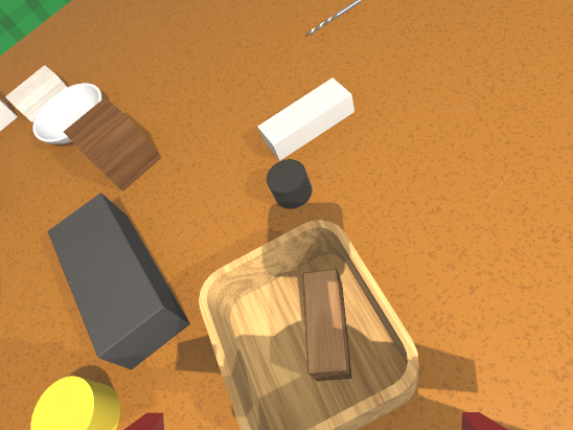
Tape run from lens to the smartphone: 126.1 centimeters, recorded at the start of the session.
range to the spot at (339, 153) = 34.5 centimeters
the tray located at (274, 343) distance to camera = 27.5 centimeters
